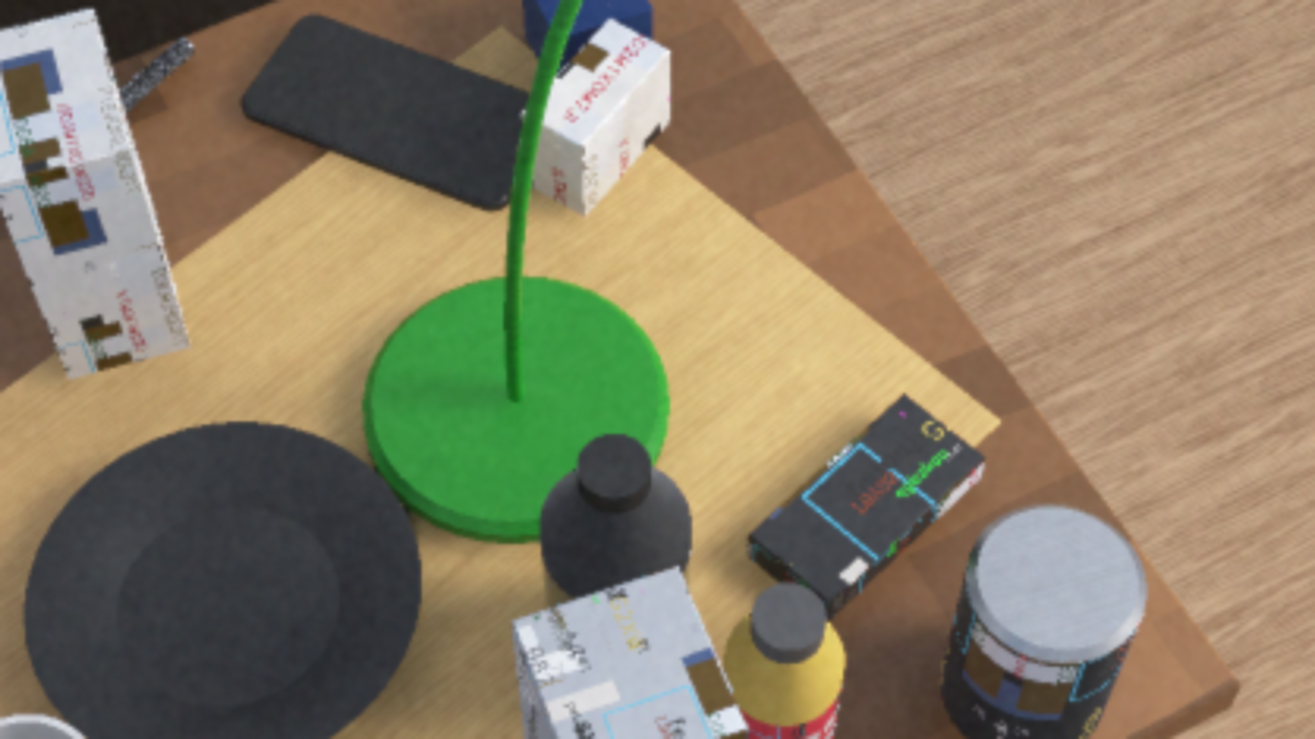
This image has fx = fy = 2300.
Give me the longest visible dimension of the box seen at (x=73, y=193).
6.9 in
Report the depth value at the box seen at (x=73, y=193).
40.1 in
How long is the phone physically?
5.7 in
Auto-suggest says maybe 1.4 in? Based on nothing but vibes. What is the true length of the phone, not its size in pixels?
5.7 in
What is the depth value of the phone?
47.6 in
